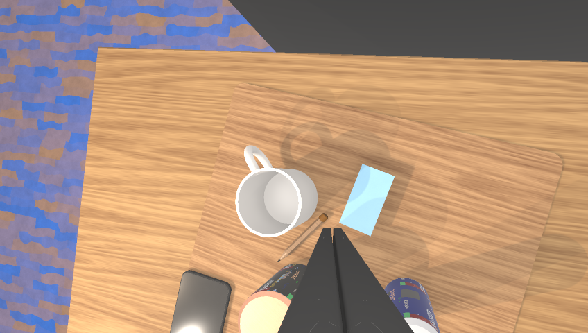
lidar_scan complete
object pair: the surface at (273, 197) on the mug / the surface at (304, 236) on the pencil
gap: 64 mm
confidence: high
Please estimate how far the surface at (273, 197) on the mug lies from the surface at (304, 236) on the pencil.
64 mm

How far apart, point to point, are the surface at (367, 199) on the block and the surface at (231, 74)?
250 mm

